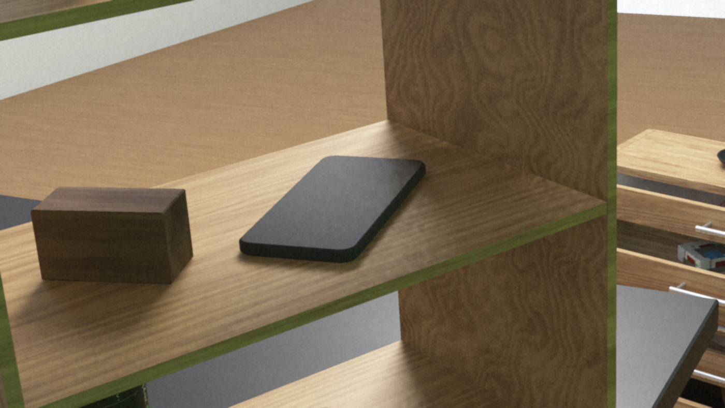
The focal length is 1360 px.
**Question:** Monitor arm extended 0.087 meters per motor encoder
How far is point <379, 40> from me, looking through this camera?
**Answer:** ~5.16 meters

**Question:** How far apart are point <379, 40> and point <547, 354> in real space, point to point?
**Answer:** ~4.29 meters

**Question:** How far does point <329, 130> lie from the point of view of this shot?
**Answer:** ~4.2 meters

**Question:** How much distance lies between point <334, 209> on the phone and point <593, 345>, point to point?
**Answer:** ~0.2 meters

